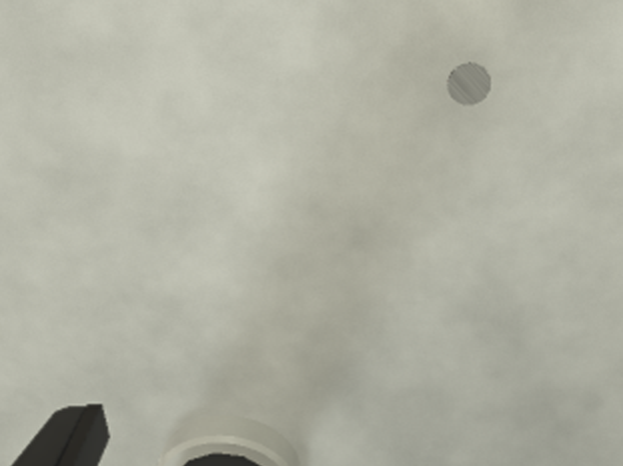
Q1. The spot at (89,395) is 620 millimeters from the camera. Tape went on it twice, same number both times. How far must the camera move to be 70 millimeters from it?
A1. It works out to 550 millimeters.

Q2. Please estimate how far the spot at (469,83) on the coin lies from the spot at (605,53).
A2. 82 millimeters

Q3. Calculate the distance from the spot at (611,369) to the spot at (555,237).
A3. It comes to 124 millimeters.

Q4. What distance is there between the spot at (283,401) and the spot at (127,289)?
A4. Straight line: 144 millimeters.

